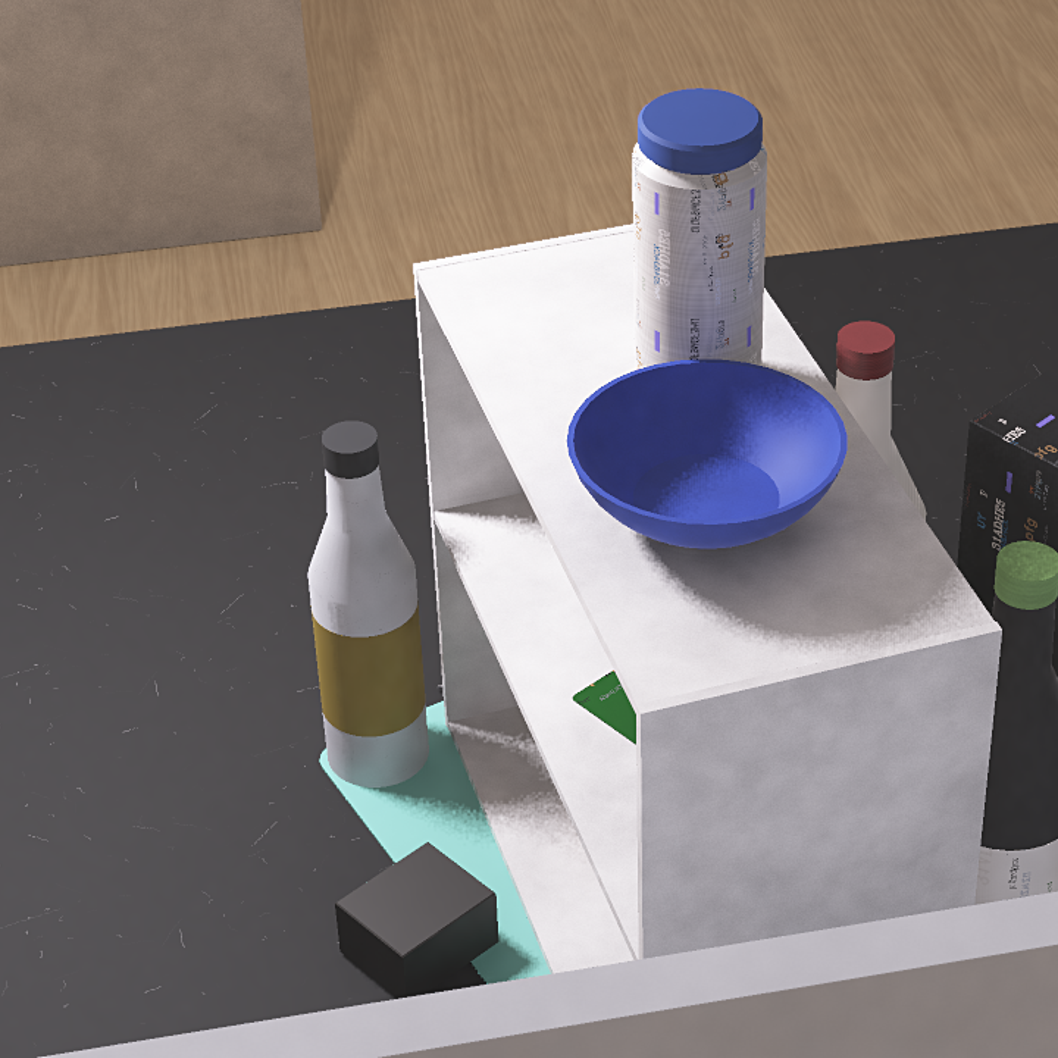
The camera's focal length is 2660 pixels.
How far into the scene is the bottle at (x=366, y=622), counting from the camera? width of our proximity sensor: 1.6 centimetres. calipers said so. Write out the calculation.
True size ≈ 5.8 cm
Opposite edges: (312, 608), (416, 599)
Apparent size = √((416 − 312)² + (608 − 599)²) = 104 px
Distance from the camera = focal length × true size / apparent size = 2660 × 5.8 / 104 = 148.3 cm
